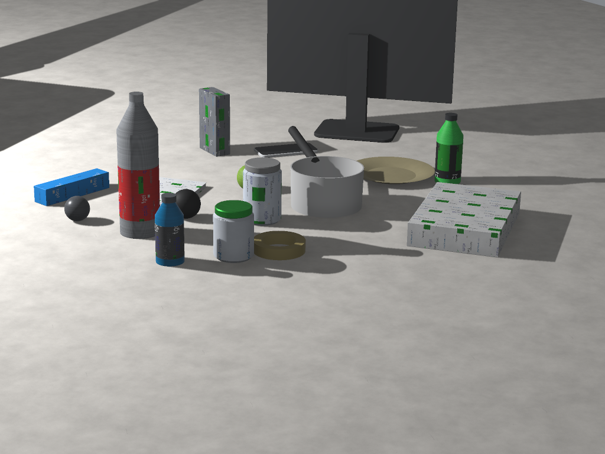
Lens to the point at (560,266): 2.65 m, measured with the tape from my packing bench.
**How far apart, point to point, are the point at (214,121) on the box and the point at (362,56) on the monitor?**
About 0.46 m.

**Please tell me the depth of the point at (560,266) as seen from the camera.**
2.65 m.

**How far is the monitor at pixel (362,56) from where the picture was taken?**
About 3.47 m.

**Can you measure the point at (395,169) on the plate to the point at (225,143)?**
About 0.45 m.

